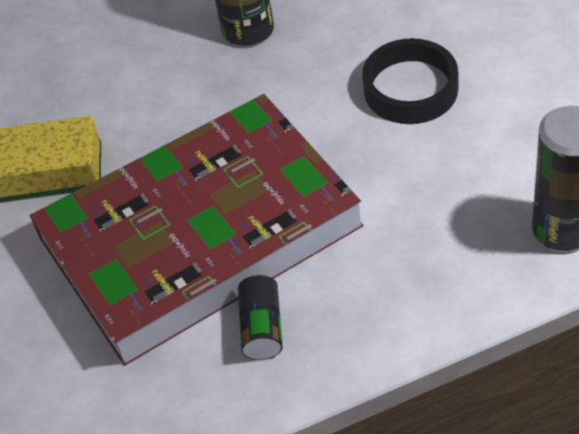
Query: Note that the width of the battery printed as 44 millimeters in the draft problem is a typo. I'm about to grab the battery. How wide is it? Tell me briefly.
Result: Just about 32 millimeters.
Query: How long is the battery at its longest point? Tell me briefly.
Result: I'd say 68 millimeters.
